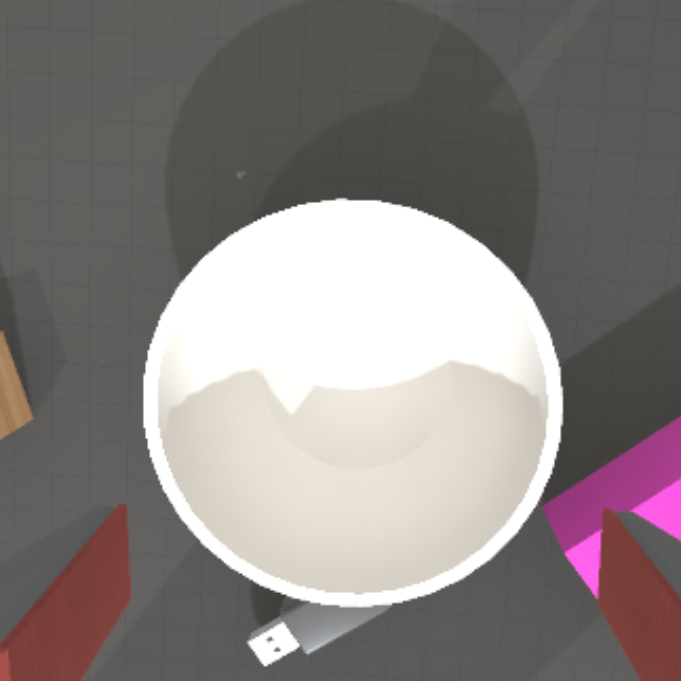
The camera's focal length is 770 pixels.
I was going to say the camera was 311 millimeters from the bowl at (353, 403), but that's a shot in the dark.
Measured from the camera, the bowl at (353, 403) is 196 millimeters away.
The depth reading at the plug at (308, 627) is 200 millimeters.
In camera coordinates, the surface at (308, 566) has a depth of 181 millimeters.
